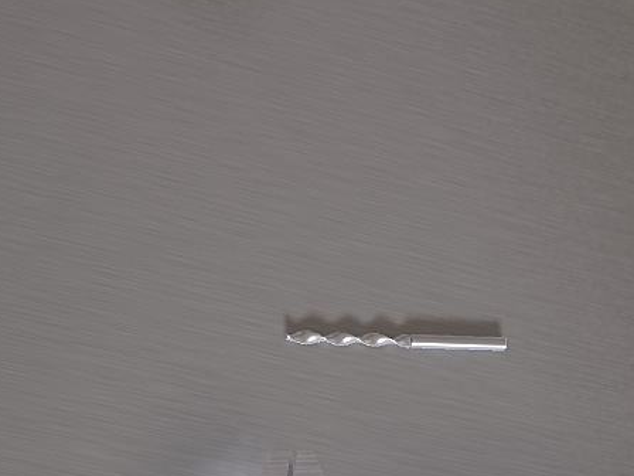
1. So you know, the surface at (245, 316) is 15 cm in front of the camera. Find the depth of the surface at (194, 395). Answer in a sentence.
The camera is 14.5 cm from the surface at (194, 395).
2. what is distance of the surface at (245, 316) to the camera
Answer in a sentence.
The camera is 15 cm from the surface at (245, 316).
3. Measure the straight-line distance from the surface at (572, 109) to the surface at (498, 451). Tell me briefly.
7.7 cm
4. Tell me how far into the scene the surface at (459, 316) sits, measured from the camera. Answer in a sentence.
That's 15.6 cm.
